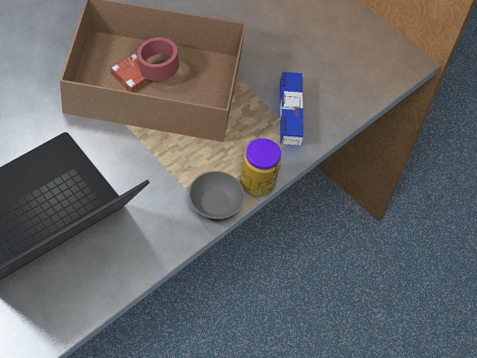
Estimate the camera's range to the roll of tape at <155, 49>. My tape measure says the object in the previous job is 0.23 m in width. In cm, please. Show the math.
Real size ≈ 9.1 cm
Edges: (138, 61), (178, 56)
Apparent size = √((178 − 138)² + (61 − 56)²) = 40 px
Focal length ≈ 1000 px
Depth = focal length × real size ÷ apparent size = 1000 × 9.1 ÷ 40 = 227.5 cm
